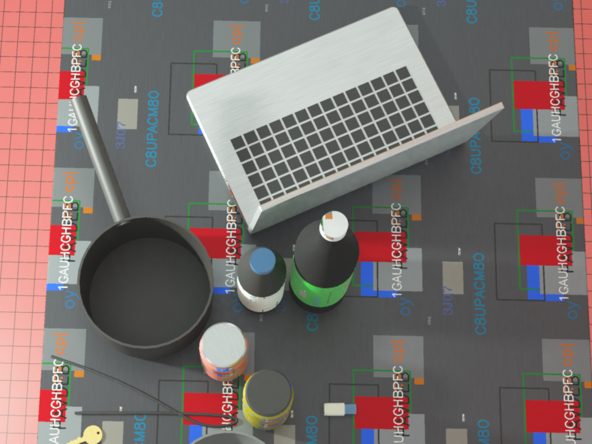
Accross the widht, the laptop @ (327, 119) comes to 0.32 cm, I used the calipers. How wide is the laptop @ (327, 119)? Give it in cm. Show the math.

0.32 cm can't be right, so I'll go by the picture.
Distance ~ 176.2 cm
Edge pixels: (217, 163), (431, 71)
Size in pixels = sqrt((431 - 217)**2 + (163 - 71)**2) = 233 px
Focal length ~ 1300 px
True size = distance * size in pixels / focal length = 176.2 * 233 / 1300 = 31.6 cm
